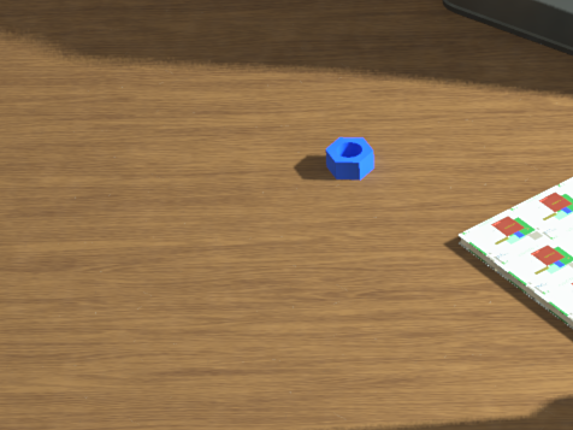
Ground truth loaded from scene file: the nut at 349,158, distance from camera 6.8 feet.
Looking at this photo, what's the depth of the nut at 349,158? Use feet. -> 6.8 feet
